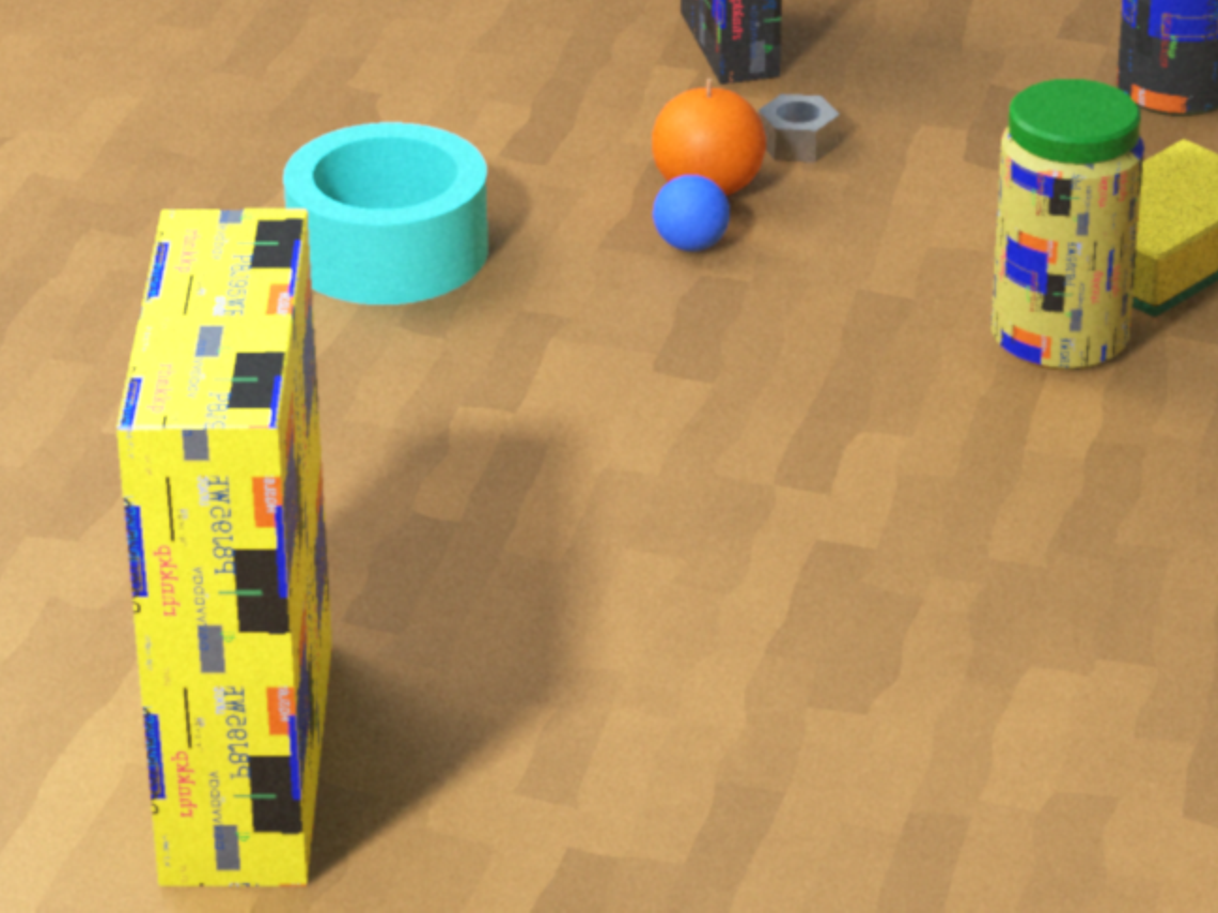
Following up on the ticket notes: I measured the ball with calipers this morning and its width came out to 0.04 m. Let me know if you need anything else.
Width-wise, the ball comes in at 0.04 m.
